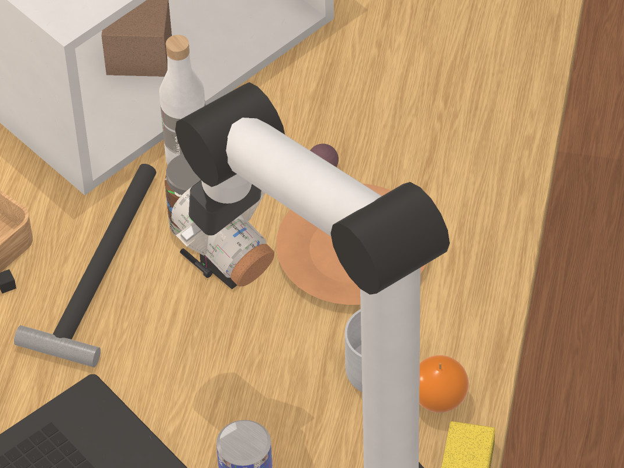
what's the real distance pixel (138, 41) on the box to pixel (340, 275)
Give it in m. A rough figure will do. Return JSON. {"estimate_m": 0.4}
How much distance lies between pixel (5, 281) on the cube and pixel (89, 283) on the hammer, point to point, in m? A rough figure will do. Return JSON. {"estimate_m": 0.1}
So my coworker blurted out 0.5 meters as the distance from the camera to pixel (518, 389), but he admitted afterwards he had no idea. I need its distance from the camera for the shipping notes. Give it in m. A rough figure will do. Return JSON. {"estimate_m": 4.3}
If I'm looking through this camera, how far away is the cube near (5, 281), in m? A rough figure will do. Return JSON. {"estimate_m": 3.5}
